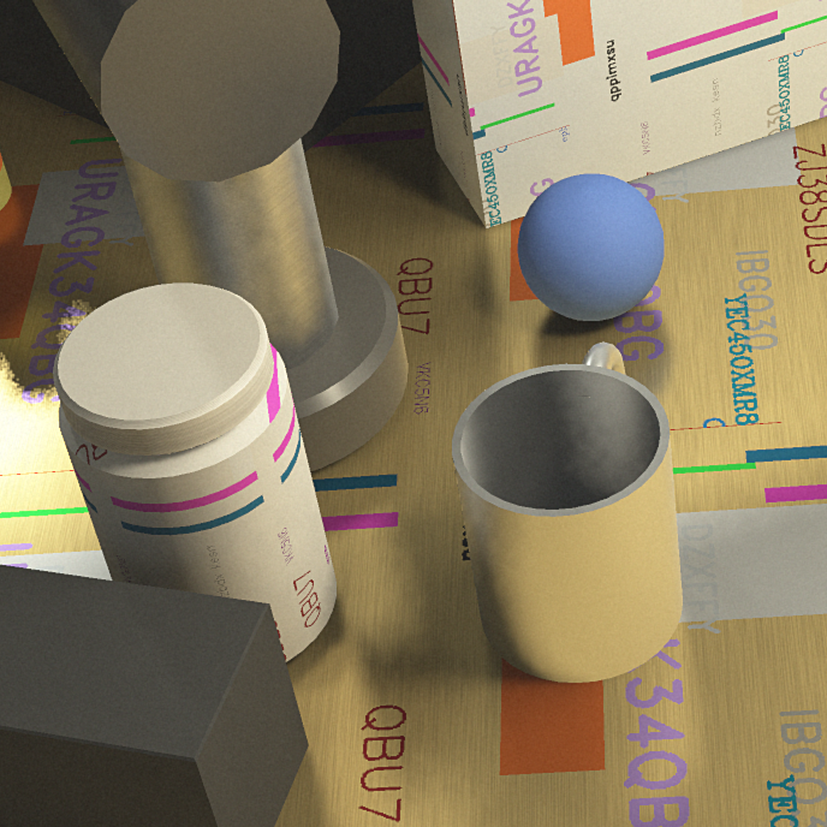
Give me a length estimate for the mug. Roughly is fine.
The span of the mug along its longest direction is 4 inches.
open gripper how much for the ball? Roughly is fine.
In reality, the ball is 2 inches wide.
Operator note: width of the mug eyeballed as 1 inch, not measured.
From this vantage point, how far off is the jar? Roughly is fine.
The z-distance from the camera to the jar is 26 inches.
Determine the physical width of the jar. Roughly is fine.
The jar measures 3 inches across.
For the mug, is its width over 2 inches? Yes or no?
Yes.
